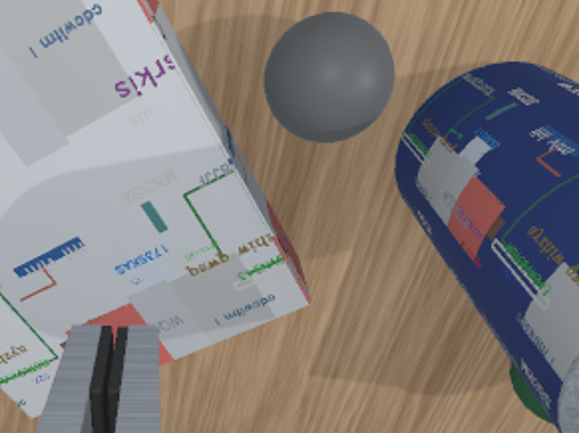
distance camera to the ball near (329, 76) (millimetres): 170
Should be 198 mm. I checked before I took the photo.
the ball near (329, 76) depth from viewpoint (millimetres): 198
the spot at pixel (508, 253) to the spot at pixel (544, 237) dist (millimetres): 12
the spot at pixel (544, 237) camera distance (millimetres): 167
